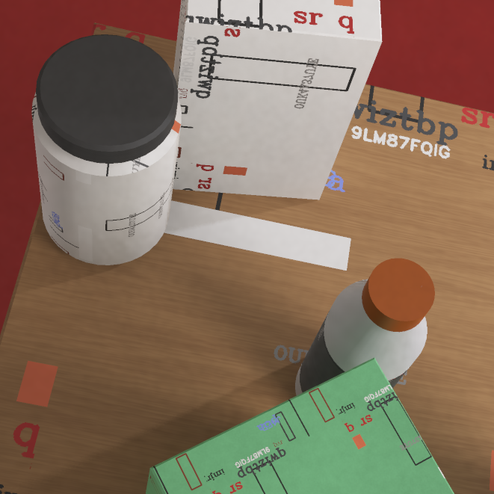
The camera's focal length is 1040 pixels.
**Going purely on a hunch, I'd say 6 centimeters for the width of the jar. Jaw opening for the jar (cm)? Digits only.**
7

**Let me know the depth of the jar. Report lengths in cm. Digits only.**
47

